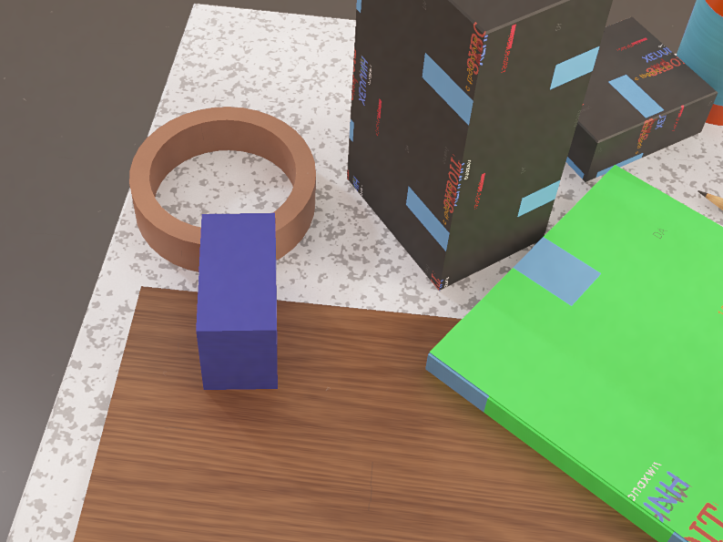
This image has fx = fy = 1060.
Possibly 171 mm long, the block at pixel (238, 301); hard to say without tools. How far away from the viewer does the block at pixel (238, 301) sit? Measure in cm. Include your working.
Real span ≈ 8.1 cm
Edge pixels: (235, 213), (237, 389)
Span in pixels = sqrt((237 - 235)^2 + (389 - 213)^2) = 176 px
Depth = focal length * real span / span in pixels = 1060 * 8.1 / 176 = 48.8 cm
